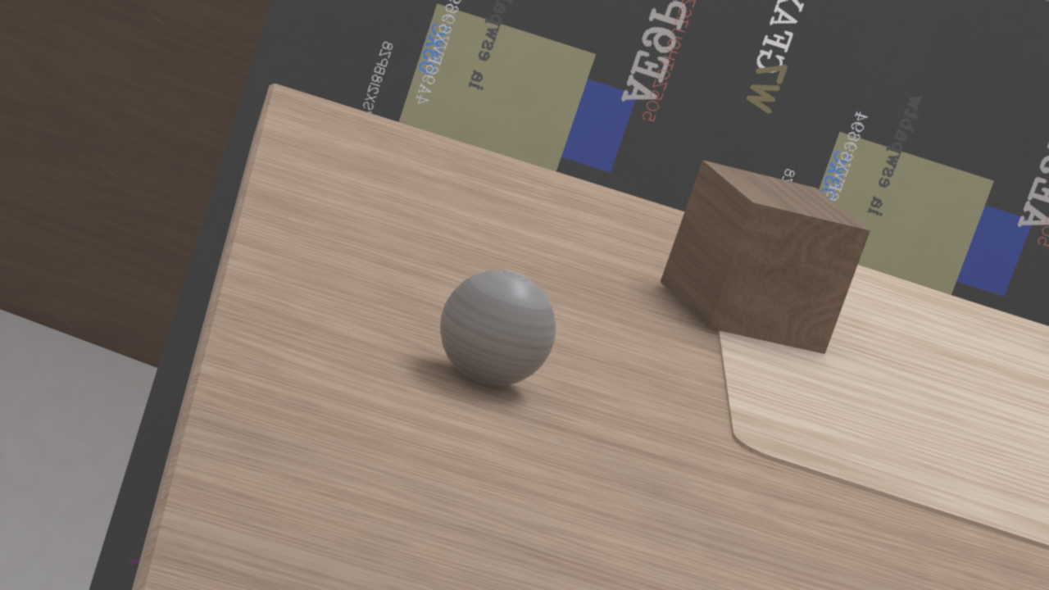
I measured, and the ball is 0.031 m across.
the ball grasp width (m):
0.031
